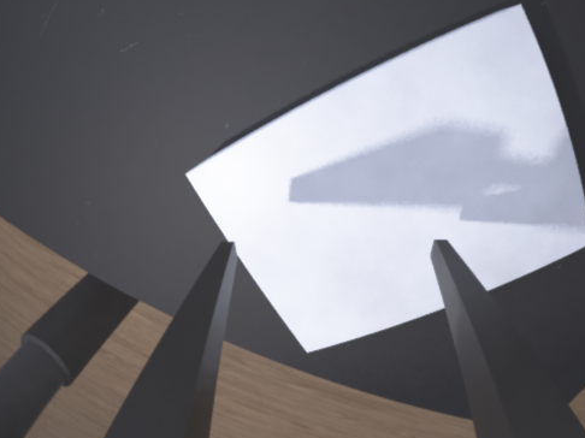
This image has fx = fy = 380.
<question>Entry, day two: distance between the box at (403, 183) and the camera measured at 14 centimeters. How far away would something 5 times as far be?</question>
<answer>70 centimeters</answer>
